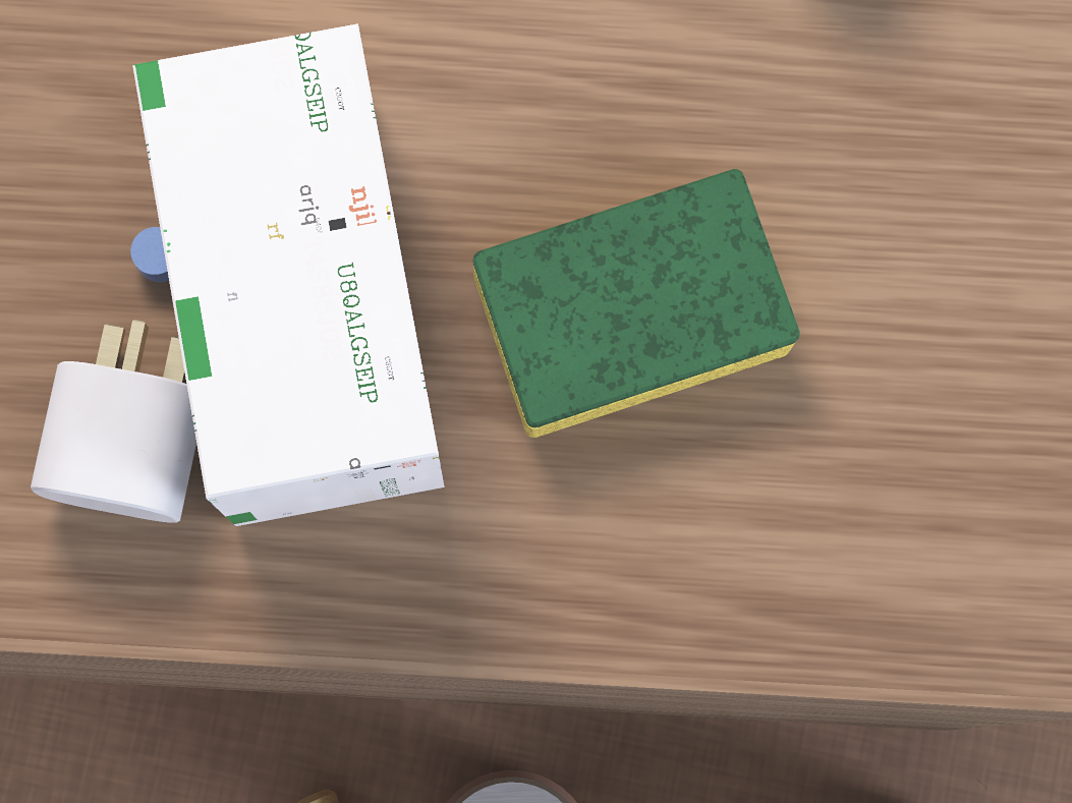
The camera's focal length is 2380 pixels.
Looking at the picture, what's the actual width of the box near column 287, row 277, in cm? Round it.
7

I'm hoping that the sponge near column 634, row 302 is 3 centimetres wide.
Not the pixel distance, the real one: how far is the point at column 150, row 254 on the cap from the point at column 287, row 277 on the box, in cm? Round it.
9

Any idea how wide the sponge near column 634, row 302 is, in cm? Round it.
6

